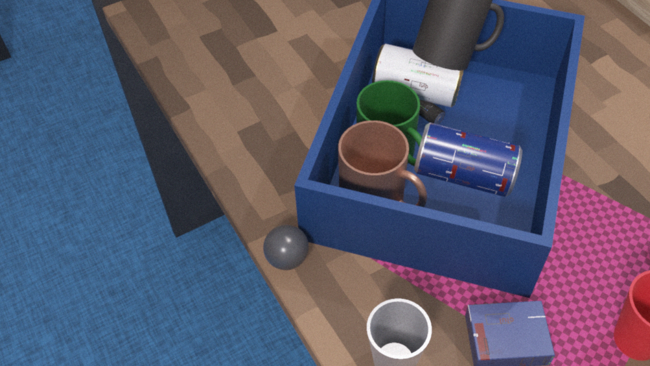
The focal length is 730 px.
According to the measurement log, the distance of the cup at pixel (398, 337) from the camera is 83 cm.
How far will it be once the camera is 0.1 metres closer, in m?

0.73 metres

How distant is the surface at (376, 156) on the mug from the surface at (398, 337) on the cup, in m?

0.242 metres

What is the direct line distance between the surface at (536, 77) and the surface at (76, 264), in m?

1.165 metres

